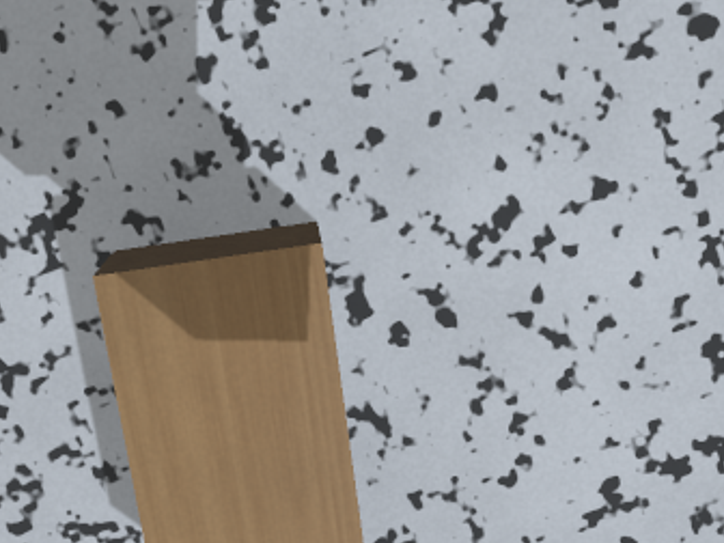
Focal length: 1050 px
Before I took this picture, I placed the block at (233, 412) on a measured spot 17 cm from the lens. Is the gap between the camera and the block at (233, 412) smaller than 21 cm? Yes
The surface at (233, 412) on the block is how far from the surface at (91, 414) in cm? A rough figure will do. 4
